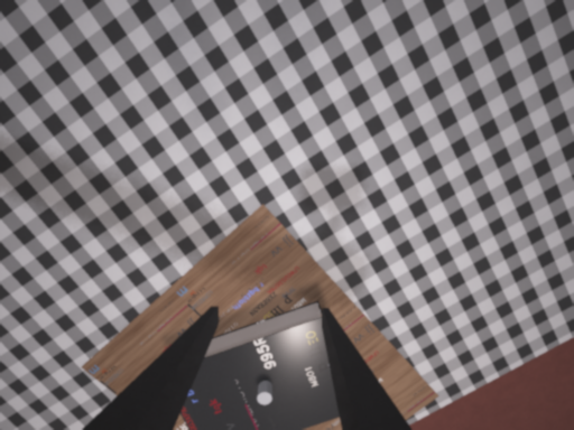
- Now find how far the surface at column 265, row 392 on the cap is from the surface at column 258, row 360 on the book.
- 3 cm
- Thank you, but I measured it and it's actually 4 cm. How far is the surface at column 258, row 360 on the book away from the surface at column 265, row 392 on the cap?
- It comes to 4 cm.
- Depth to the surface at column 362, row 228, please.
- It's 33 cm away.
